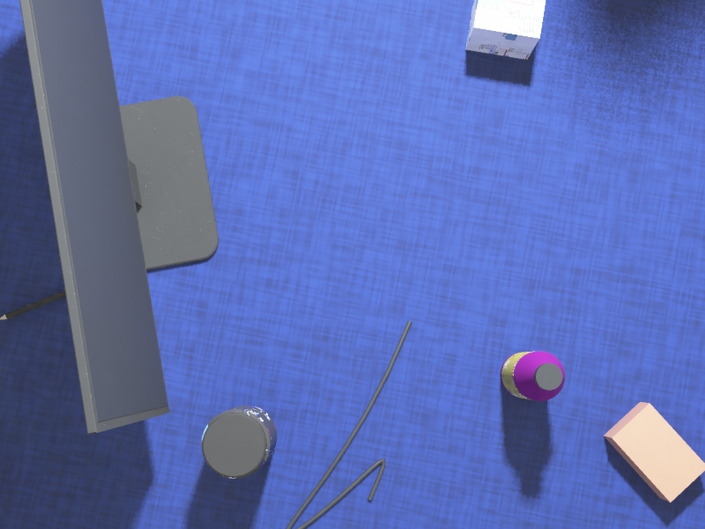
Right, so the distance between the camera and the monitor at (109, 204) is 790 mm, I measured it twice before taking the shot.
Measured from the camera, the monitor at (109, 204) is 790 mm away.
